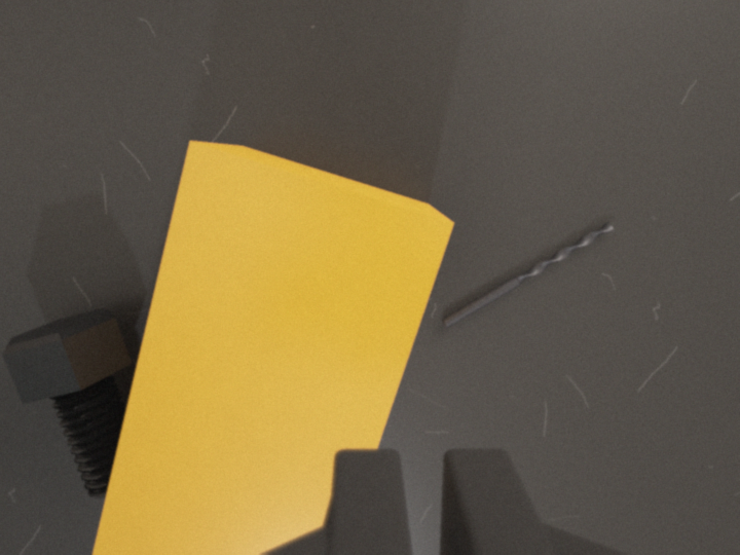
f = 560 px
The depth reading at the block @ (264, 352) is 136 millimetres.
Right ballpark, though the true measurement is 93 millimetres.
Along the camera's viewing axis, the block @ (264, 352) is 93 millimetres out.
